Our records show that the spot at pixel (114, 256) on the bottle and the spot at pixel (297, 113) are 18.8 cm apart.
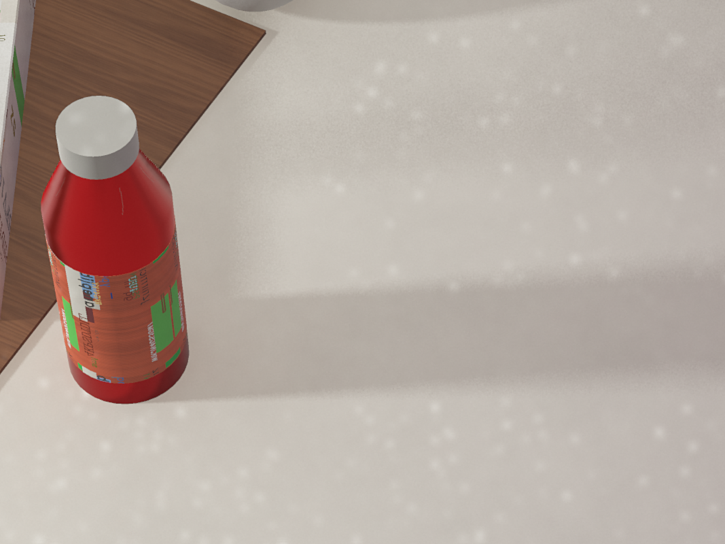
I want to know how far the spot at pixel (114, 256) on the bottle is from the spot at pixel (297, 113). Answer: 18.8 cm.
